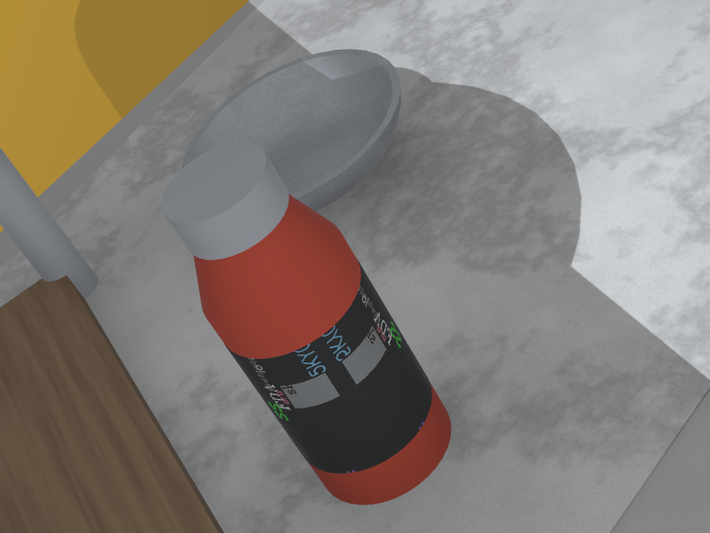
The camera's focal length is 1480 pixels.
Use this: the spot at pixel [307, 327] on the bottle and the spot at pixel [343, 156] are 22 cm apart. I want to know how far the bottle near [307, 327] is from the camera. 46.7 cm
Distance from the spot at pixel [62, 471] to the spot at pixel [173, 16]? 73.7 cm
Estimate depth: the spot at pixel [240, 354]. 48 cm
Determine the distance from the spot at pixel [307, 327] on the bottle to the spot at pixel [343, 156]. 22 cm
